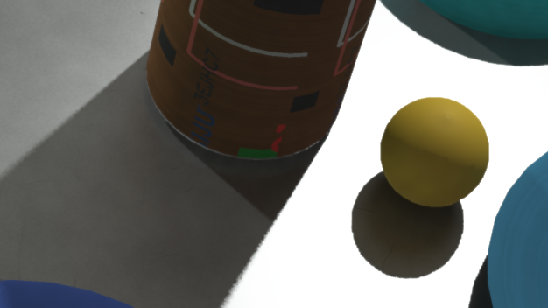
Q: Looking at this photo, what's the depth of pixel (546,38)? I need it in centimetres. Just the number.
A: 86.4
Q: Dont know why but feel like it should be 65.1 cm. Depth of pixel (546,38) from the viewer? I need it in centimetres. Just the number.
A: 86.4
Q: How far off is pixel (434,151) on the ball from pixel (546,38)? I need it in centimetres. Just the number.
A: 11.7
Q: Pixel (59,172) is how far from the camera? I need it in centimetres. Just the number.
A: 77.5
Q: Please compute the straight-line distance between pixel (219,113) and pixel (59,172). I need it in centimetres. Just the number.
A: 6
